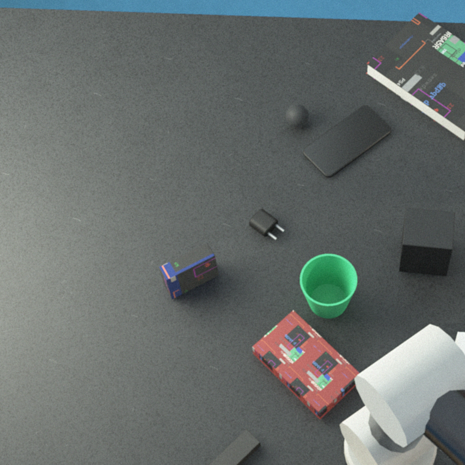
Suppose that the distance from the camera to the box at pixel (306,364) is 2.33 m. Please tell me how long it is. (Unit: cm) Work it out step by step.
Distance ~ 233.0 cm (your figure)
Endpoints: (271, 329), (341, 398)
Size in the image = sqrt((341 - 271)**2 + (398 - 329)**2) = 98 px
Focal length ~ 1120 px
Physical size = distance * size in the image / focal length = 233.0 * 98 / 1120 = 20.4 cm
